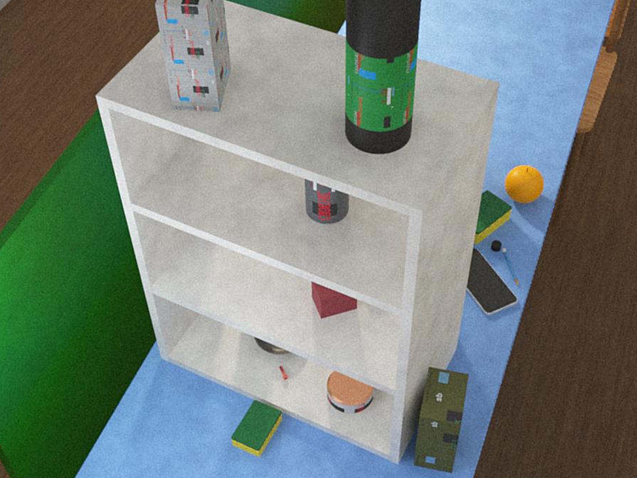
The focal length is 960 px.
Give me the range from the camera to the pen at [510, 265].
1.94 metres
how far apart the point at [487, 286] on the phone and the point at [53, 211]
0.85 metres
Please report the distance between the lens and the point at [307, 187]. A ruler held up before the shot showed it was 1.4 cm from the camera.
It looks closer to 1.4 metres, so I'd double-check that 1.4 cm.
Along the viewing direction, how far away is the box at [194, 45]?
1.22 metres
